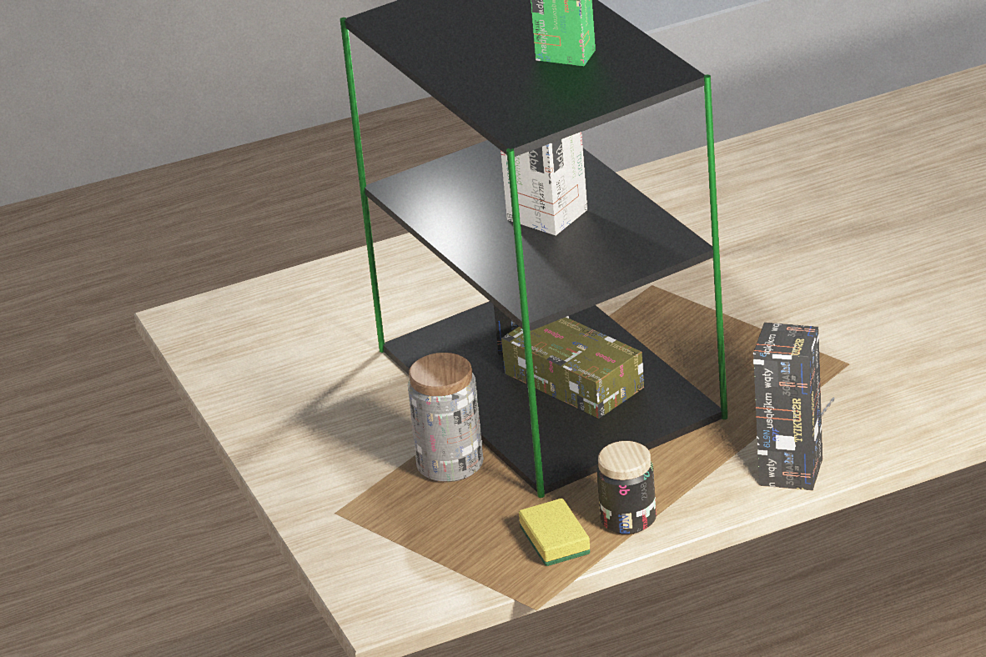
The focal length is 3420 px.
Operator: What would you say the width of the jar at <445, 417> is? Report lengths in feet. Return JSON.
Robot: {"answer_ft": 0.3}
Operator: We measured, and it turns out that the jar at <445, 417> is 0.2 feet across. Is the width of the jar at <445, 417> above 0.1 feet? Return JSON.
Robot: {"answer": true}
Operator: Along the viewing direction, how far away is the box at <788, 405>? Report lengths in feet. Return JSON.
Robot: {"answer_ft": 9.9}
